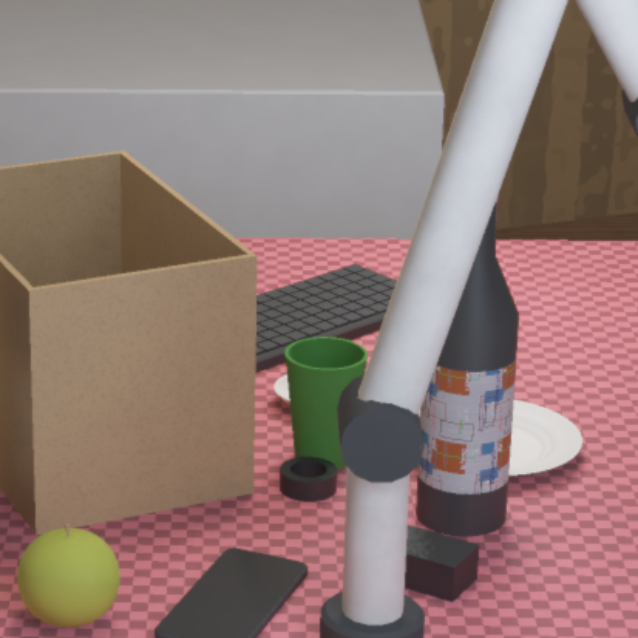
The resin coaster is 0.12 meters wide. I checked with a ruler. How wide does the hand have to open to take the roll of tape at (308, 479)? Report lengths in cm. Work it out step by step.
Depth ~ 193.1 cm
Edge pixels: (280, 479), (335, 479)
Span in the image = 335 - 280 = 55 px
Focal length ~ 2250 px
Actual span = depth * span in the image / focal length = 193.1 * 55 / 2250 = 4.7 cm
